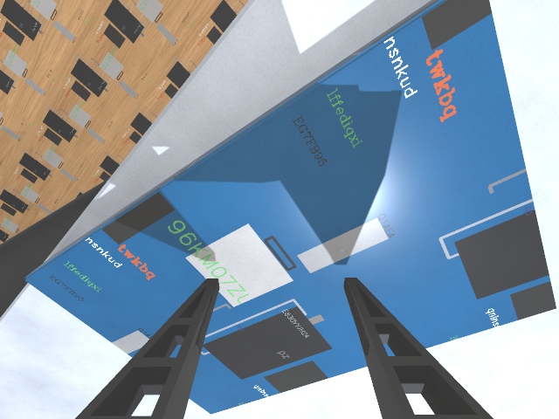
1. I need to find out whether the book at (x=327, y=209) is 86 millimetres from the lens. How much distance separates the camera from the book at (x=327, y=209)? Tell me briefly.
Looks like 110 millimetres.
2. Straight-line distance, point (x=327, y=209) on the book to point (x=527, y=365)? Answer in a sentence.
That's roughly 201 millimetres.
